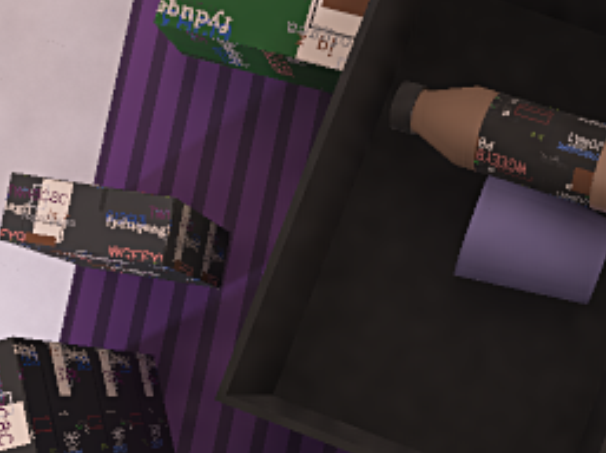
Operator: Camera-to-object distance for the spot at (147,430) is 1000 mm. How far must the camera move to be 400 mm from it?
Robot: 600 mm.
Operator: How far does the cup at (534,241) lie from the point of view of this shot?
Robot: 971 mm.
